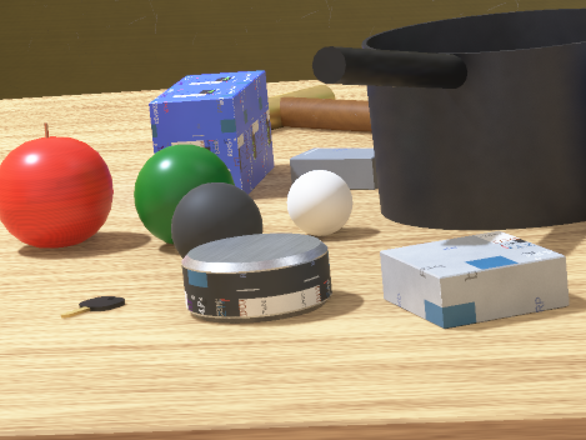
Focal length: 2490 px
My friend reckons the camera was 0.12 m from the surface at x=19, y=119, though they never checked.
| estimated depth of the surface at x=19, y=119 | 2.26 m. |
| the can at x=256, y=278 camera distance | 1.4 m. |
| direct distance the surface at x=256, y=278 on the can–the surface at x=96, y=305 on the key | 0.12 m. |
